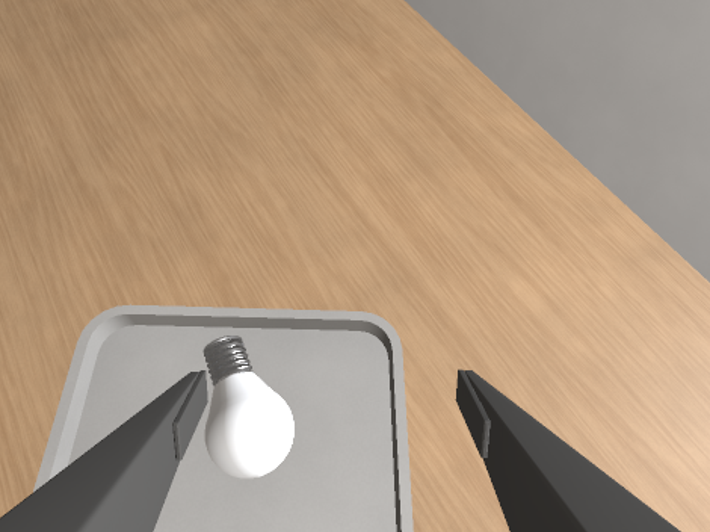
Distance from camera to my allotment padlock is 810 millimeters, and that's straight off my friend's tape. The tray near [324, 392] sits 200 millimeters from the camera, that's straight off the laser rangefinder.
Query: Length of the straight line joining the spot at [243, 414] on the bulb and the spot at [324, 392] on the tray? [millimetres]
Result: It comes to 44 millimeters.
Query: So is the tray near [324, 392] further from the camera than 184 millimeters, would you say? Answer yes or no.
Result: Yes.
